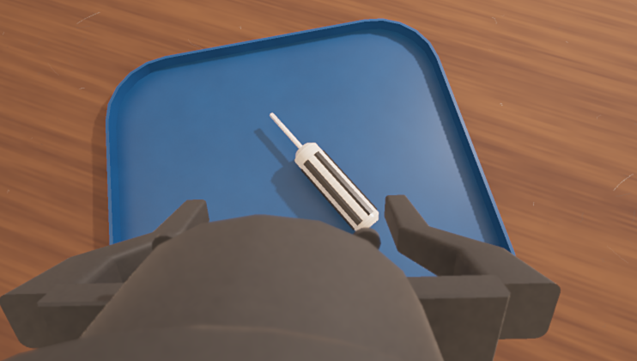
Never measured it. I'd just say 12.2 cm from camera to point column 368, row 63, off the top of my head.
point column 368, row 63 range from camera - 24 cm
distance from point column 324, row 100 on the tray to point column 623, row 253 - 21.8 cm
